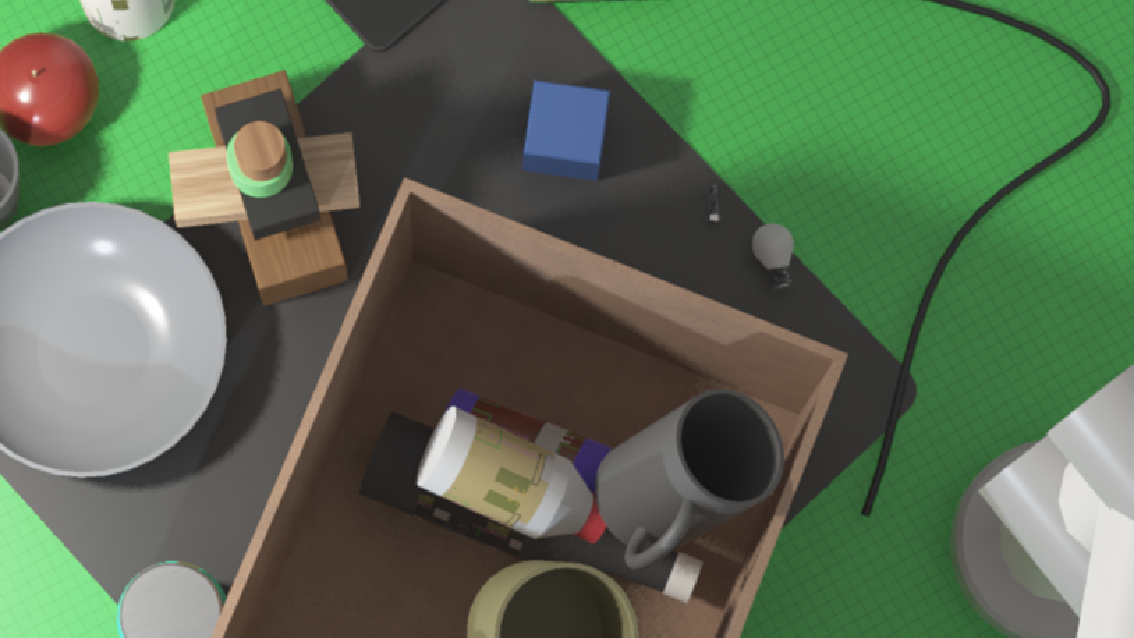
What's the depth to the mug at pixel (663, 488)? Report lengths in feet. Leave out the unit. 7
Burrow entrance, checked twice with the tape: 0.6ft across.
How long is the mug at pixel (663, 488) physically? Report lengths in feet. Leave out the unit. 0.4
